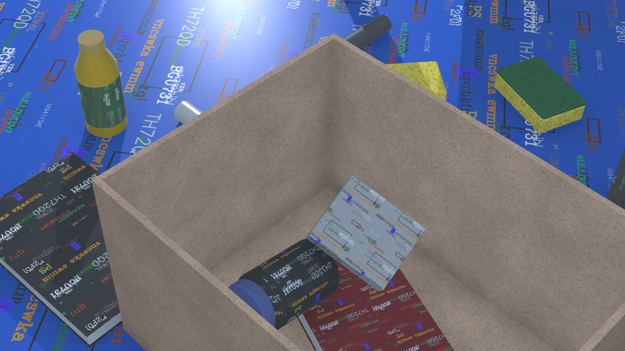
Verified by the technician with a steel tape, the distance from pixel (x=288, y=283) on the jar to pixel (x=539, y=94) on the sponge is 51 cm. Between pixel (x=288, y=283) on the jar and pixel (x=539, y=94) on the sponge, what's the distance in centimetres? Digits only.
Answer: 51
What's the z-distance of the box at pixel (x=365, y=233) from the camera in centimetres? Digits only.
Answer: 97.3
